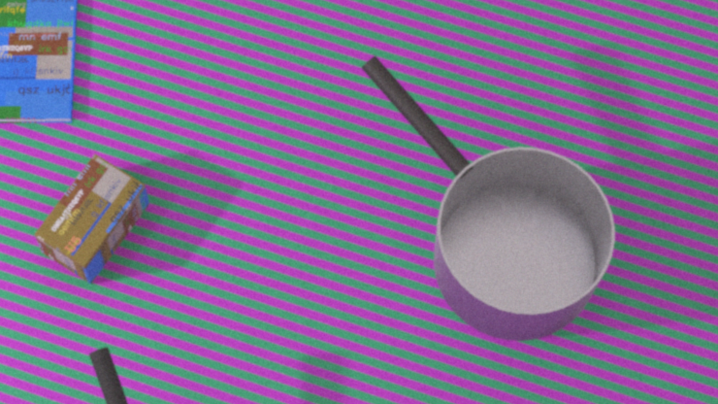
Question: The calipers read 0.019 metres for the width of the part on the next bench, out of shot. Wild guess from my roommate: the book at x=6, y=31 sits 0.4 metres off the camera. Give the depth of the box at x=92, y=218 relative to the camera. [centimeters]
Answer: 213

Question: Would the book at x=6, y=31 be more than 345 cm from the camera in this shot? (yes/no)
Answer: No.

